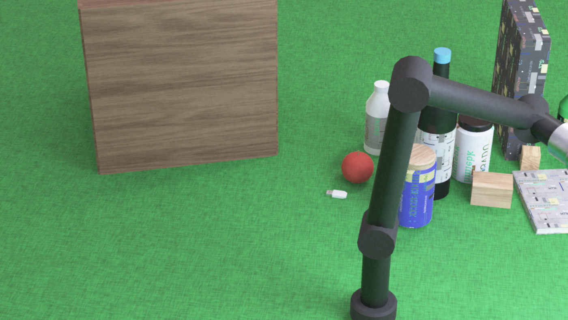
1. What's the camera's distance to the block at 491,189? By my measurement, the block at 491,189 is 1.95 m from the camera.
1.95 m from the camera.
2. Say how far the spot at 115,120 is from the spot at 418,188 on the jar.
0.59 m
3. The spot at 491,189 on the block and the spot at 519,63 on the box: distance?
0.25 m
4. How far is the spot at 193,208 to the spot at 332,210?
It comes to 0.26 m.
